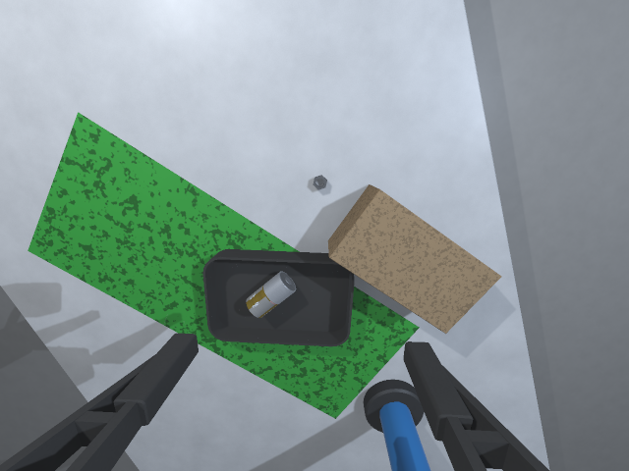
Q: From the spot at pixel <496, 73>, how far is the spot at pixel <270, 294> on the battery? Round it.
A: Around 106 centimeters.
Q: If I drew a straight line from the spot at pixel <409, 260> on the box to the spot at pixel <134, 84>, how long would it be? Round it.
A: Around 37 centimeters.
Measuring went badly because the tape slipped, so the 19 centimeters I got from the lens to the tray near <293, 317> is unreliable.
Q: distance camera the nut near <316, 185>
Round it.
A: Around 32 centimeters.
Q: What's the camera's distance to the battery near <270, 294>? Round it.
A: Around 33 centimeters.
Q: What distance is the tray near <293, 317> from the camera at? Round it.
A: Around 37 centimeters.
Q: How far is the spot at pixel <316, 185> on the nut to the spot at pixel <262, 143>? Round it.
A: Around 8 centimeters.
